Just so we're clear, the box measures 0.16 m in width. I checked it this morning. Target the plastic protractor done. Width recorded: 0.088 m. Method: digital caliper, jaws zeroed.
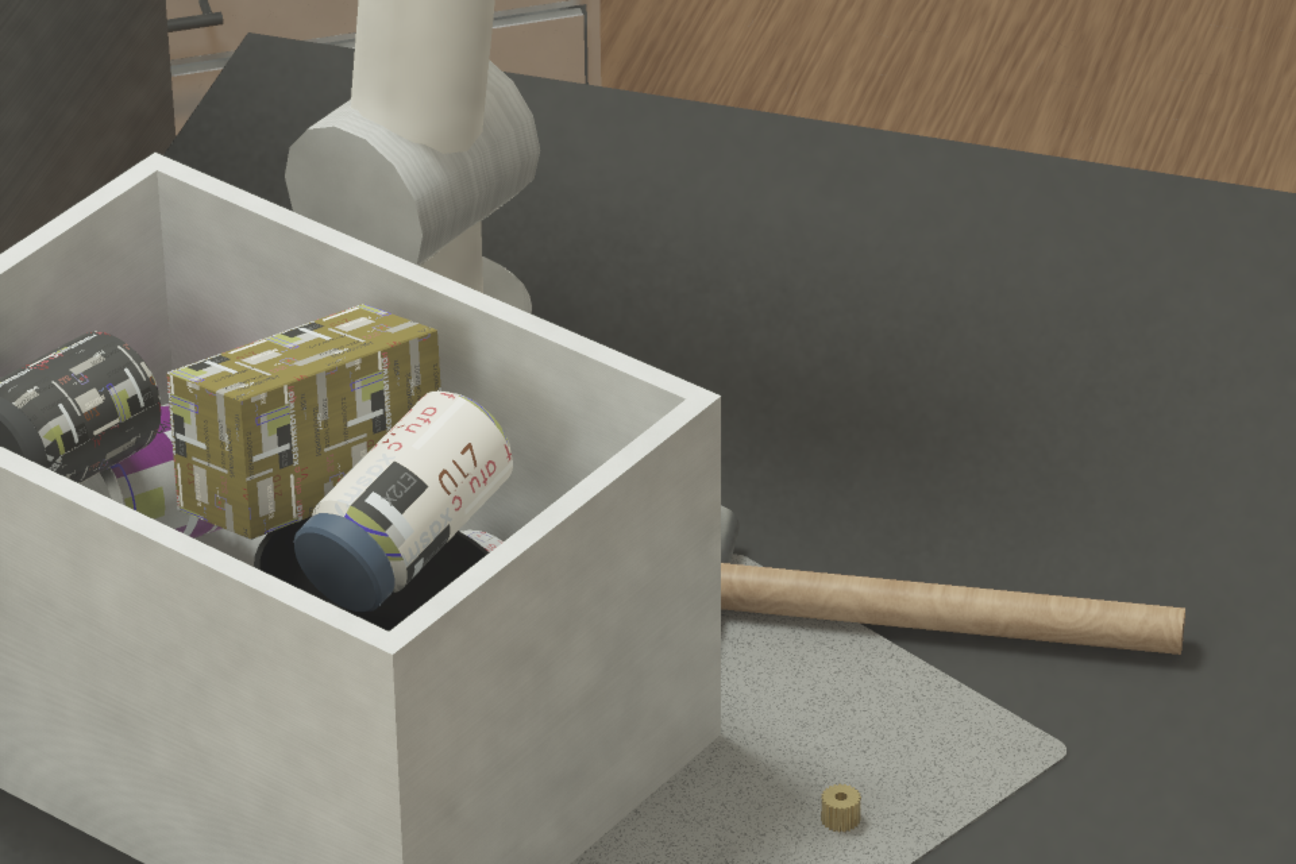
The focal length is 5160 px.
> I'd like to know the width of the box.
Using the given value, 0.16 m.
